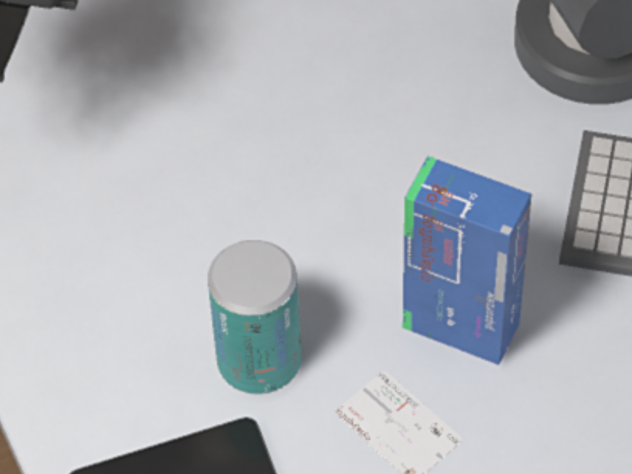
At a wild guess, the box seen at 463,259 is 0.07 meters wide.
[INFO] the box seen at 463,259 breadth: 0.09 meters
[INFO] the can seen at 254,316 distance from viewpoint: 1.61 meters
